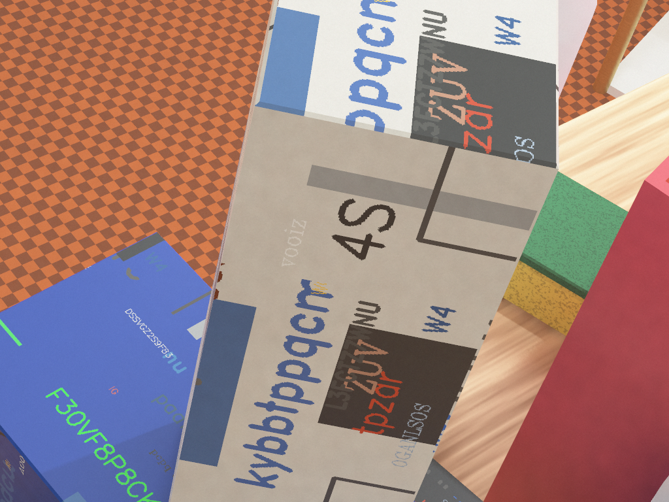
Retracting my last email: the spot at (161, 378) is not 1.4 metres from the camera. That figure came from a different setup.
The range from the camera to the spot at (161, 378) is 0.534 metres.
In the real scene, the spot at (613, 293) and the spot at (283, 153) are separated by 0.271 metres, point to point.
